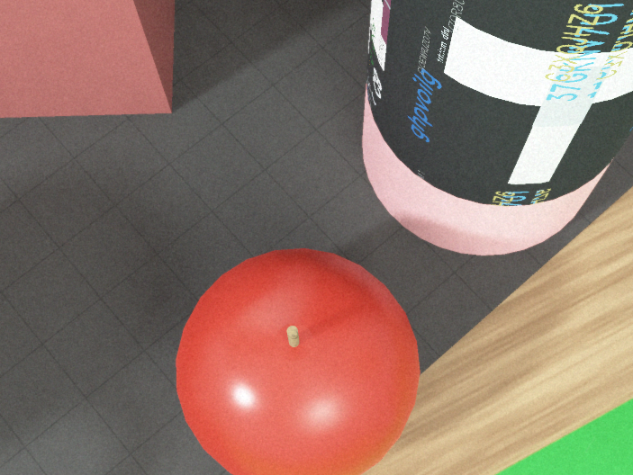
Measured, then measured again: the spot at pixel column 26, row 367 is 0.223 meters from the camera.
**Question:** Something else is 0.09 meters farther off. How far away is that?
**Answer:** 0.313 meters

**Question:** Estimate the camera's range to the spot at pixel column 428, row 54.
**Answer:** approximately 0.161 meters

